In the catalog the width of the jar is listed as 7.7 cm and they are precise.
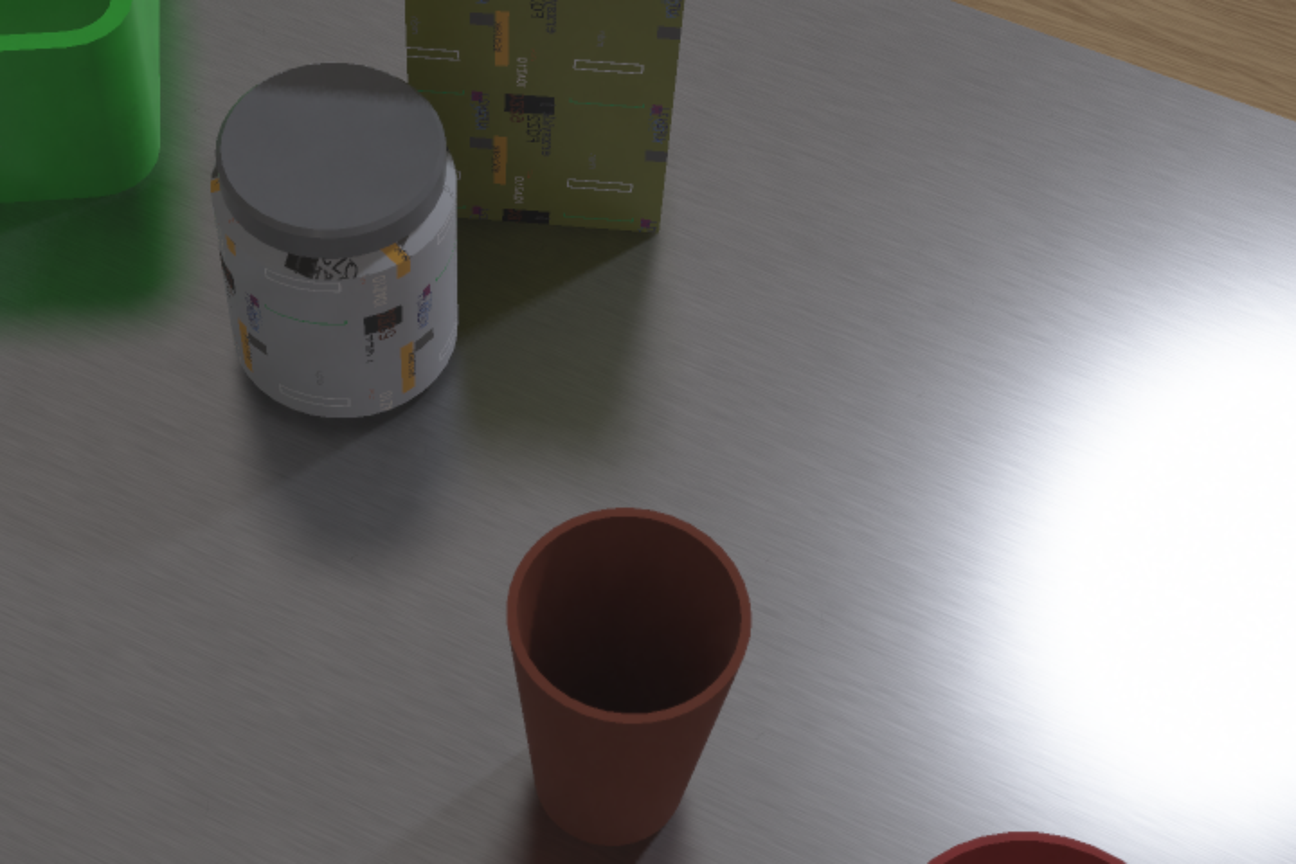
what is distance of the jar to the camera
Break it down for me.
Actual size = 7.7 cm (from the question)
Endpoints: (218, 240), (456, 240)
Size in pixels = 456 - 218 = 238 px
Focal length ≈ 2230 px
Depth = focal length × actual size / size in pixels = 2230 × 7.7 / 238 = 72.1 cm
